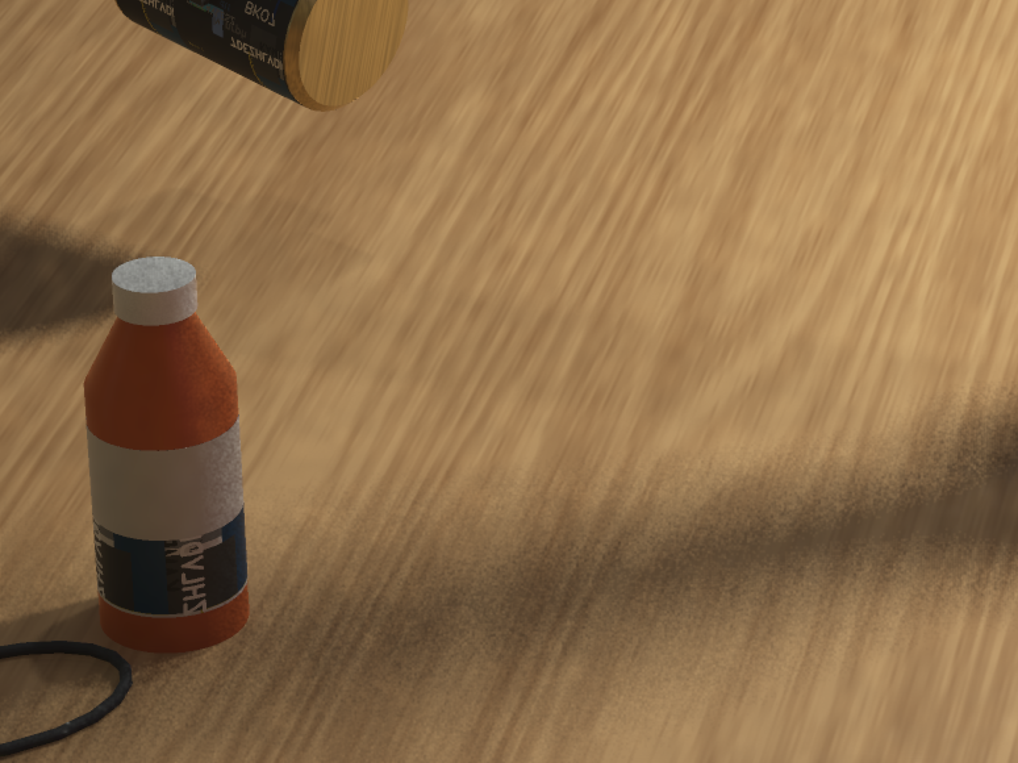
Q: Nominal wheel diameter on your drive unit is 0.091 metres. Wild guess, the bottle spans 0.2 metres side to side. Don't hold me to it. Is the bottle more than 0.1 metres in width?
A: No.
